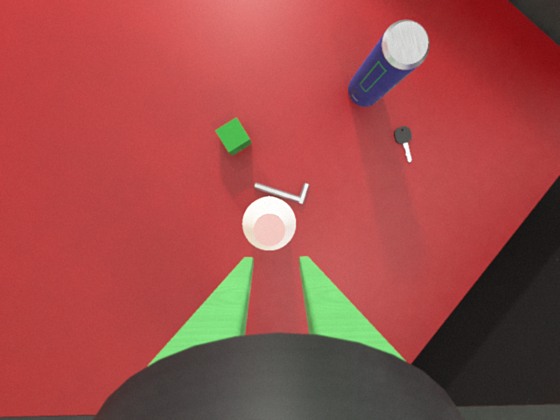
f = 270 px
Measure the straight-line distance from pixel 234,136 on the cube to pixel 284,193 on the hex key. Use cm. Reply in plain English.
Straight-line distance, pixel 234,136 on the cube to pixel 284,193 on the hex key: 11.3 cm.

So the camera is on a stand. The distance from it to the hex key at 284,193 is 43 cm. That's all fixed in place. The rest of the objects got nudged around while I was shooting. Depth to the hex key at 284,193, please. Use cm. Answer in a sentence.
Relative to the camera, the hex key at 284,193 sits at a depth of 43 cm.

